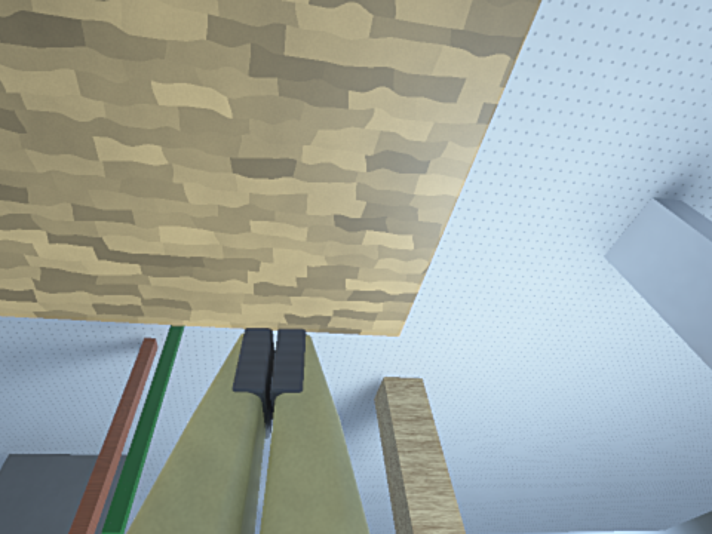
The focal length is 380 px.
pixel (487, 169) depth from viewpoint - 47in
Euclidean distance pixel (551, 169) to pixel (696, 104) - 15in
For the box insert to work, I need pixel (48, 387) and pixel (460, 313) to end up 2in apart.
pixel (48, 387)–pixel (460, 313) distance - 76in
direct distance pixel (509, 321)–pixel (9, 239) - 69in
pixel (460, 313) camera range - 65in
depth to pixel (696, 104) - 45in
